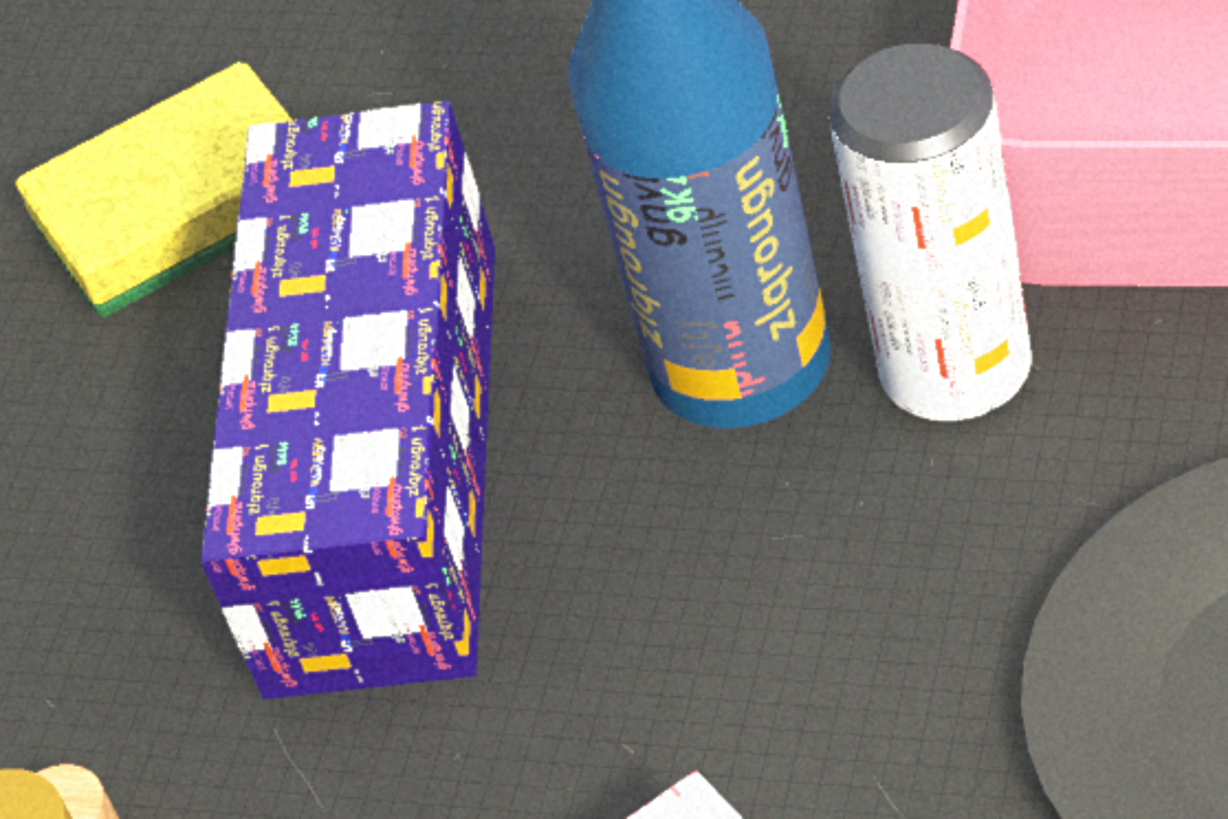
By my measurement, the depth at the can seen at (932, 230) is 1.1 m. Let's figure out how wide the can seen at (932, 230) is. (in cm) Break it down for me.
Depth = 110.0 cm (given)
Endpoints: (855, 245), (1011, 219)
Span in pixels = sqrt((1011 - 855)^2 + (245 - 219)^2) = 158 px
Focal length ≈ 3420 px
Real span = depth * span in pixels / focal length = 110.0 * 158 / 3420 = 5.1 cm
